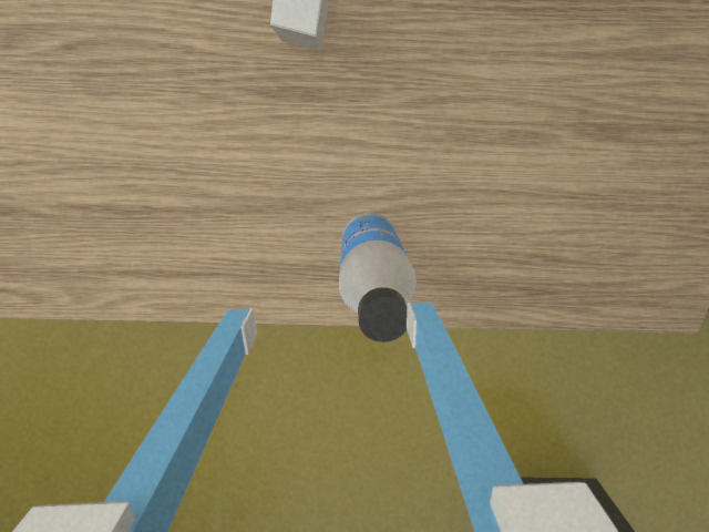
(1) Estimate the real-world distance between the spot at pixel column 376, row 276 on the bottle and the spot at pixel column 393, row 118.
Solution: Roughly 17.5 centimeters
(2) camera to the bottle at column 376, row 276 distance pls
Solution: Roughly 21.4 centimeters
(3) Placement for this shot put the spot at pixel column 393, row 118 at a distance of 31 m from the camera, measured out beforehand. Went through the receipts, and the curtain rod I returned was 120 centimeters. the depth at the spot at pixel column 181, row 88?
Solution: Roughly 30 centimeters
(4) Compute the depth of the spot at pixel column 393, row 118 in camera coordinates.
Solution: About 31.1 centimeters, going by the photo. Is 31 m a typo?
